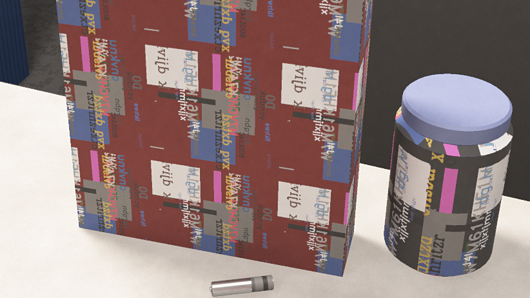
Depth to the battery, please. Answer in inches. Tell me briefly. The battery is at a depth of 25.9 inches.
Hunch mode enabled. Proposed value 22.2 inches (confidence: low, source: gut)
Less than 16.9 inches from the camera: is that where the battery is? no
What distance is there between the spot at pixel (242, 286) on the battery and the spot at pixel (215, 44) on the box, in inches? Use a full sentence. From the spot at pixel (242, 286) on the battery to the spot at pixel (215, 44) on the box it is 6.9 inches.
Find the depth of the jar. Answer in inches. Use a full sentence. Along the camera's viewing axis, the jar is 24.7 inches out.
